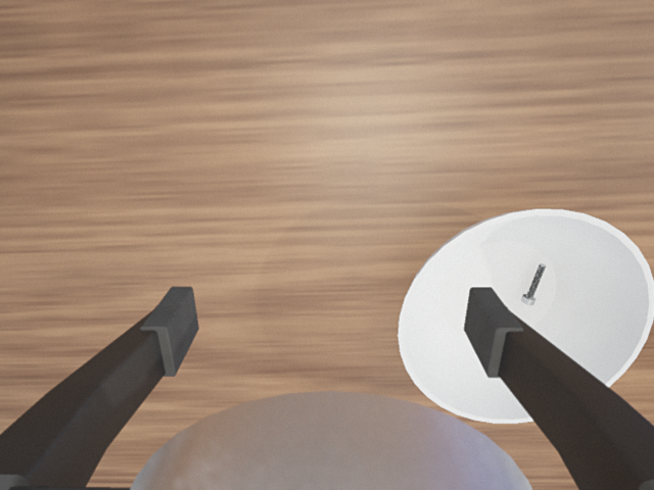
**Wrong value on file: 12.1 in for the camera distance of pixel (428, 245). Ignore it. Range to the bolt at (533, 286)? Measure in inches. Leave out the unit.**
9.4

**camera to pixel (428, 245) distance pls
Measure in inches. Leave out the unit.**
9.5

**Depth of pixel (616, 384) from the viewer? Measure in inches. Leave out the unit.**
10.8

